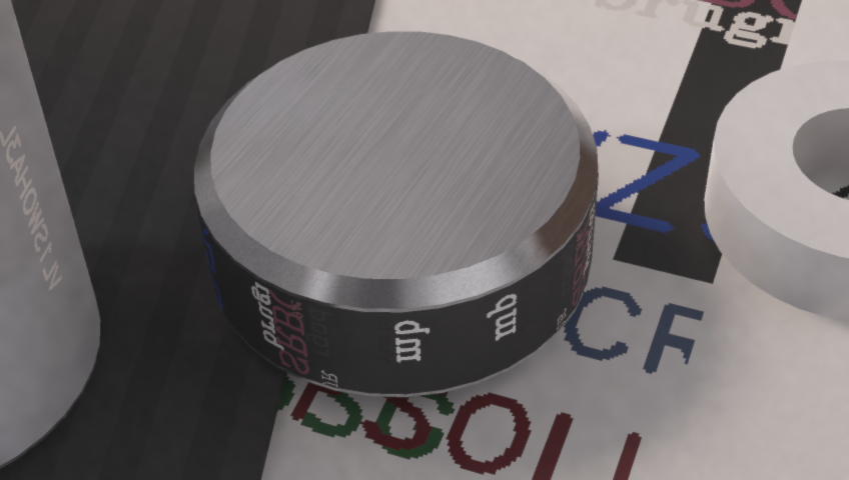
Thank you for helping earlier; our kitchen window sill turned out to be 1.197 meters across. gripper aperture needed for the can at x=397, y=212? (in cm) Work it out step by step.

Distance ≈ 29.3 cm
Opposite edges: (198, 214), (595, 214)
Apparent size = 595 - 198 = 397 px
Focal length ≈ 1440 px
Real size = distance * apparent size / focal length = 29.3 * 397 / 1440 = 8.1 cm
